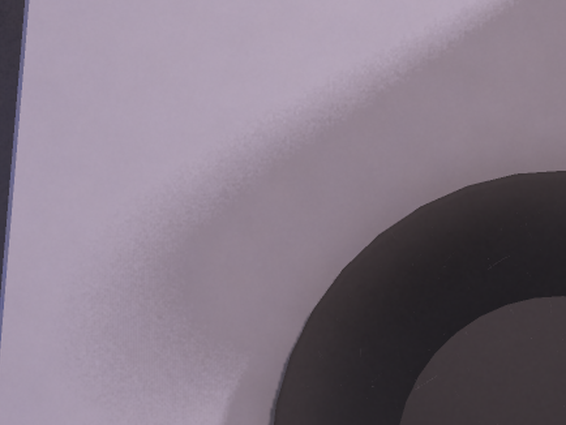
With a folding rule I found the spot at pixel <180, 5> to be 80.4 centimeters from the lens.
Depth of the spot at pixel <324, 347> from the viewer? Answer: It's 77.9 centimeters away.
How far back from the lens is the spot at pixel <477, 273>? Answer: Depth: 78.5 centimeters.
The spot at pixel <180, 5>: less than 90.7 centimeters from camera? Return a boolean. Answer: true
